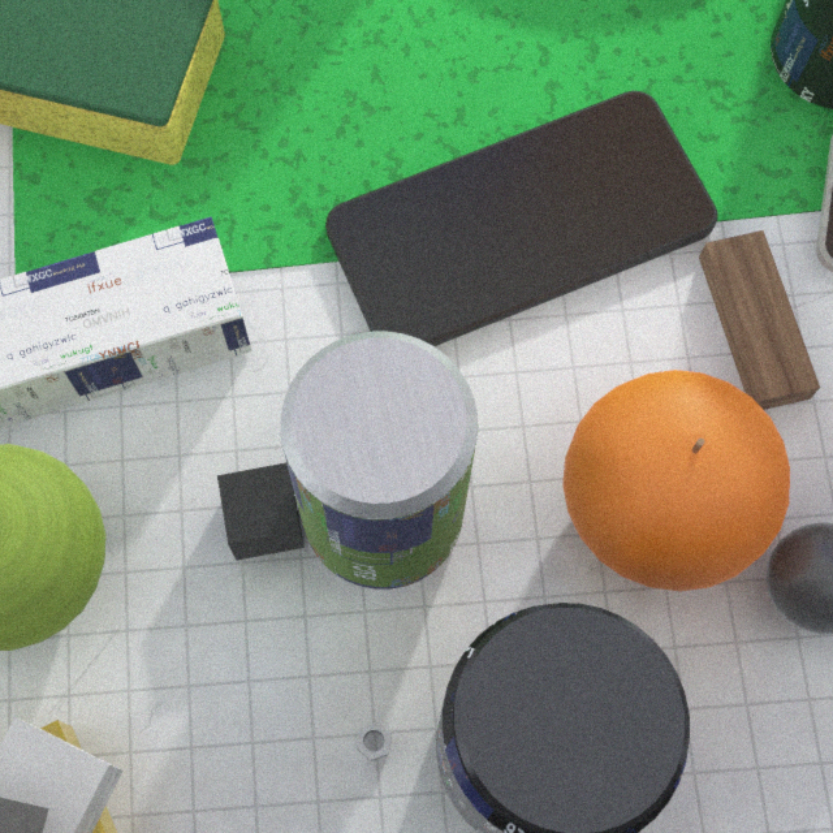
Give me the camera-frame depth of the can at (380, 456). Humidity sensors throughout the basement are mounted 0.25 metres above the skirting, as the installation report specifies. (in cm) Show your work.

Actual span ≈ 6.1 cm
Opposite edges: (286, 460), (473, 460)
Span in pixels = 473 - 286 = 187 px
Focal length ≈ 1390 px
Depth = focal length * actual span / span in pixels = 1390 * 6.1 / 187 = 45.3 cm
